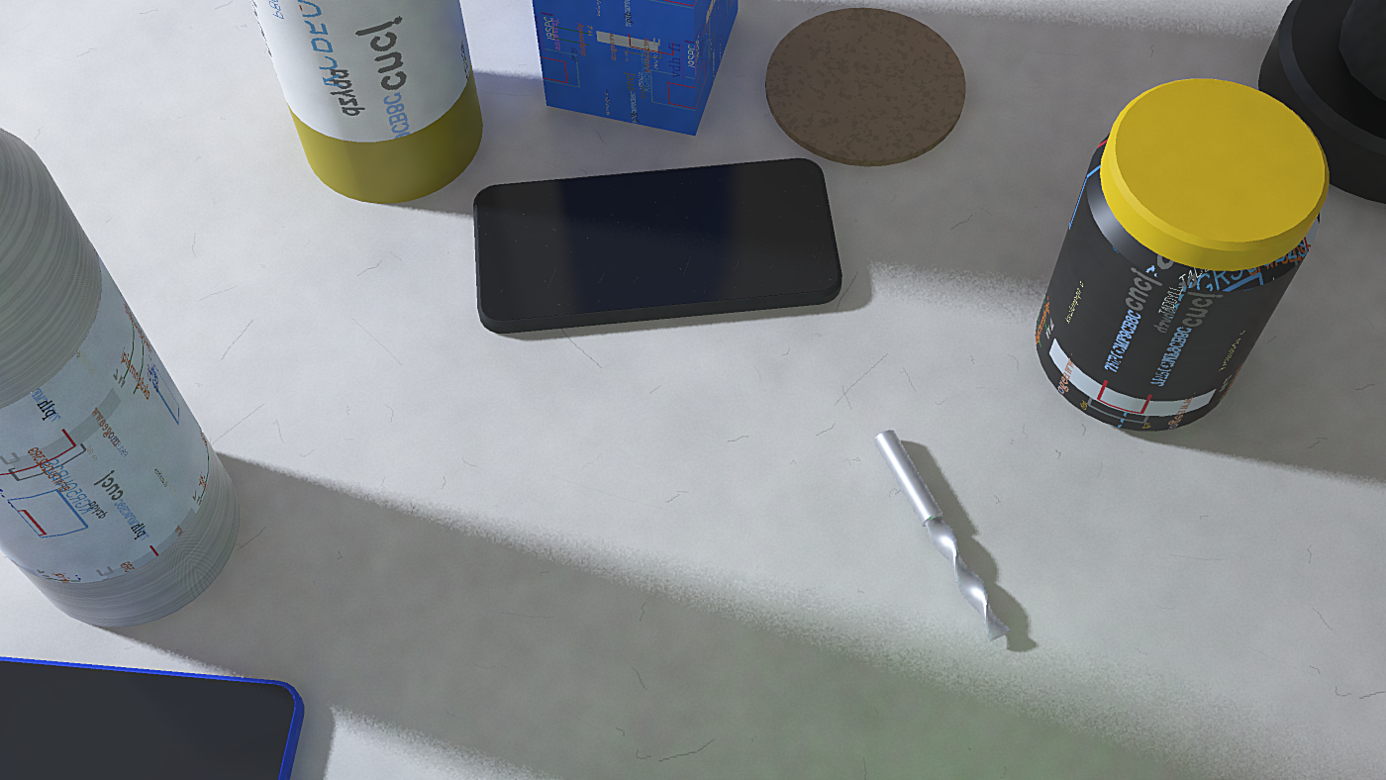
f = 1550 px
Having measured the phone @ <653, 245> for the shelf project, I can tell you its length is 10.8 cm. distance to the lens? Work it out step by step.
Physical size ≈ 10.8 cm (from the question)
Edges: (475, 261), (833, 228)
Apparent size = √((833 - 475)² + (261 - 228)²) = 360 px
Distance = focal length · physical size / apparent size = 1550 · 10.8 / 360 = 46.5 cm
